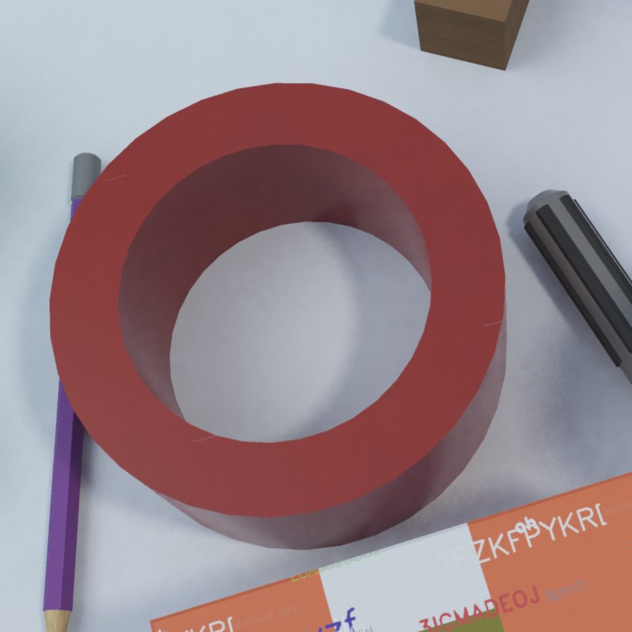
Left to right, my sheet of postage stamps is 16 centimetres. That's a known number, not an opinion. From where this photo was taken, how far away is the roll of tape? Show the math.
Real size ≈ 11.0 cm
Edge pixels: (49, 316), (506, 316)
Size in the image = 506 − 49 = 457 px
Focal length ≈ 1260 px
Distance = focal length × real size ÷ size in the image = 1260 × 11.0 ÷ 457 = 30.3 cm
